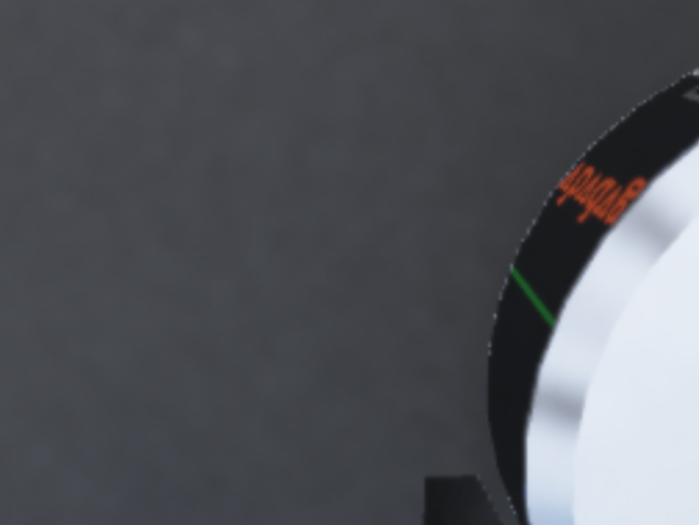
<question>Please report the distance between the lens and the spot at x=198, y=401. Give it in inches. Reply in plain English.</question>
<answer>6 inches.</answer>
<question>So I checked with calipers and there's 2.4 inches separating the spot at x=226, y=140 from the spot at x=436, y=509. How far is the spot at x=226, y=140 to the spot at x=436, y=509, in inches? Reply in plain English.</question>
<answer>That's given as 2.4 inches.</answer>
